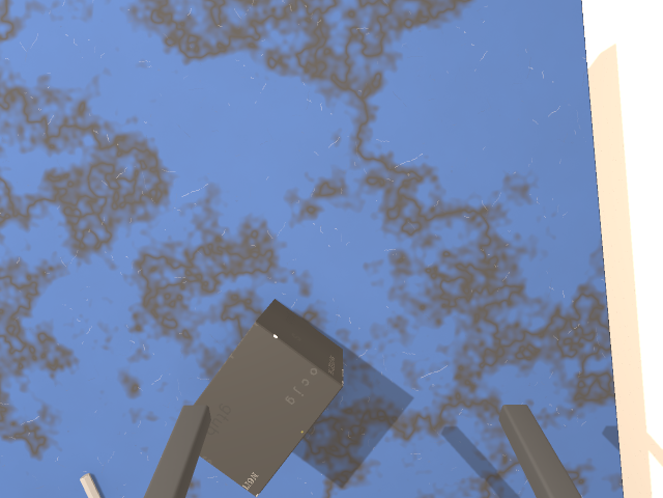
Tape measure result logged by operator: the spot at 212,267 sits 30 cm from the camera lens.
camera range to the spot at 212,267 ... 30 cm
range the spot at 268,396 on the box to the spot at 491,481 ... 21 cm
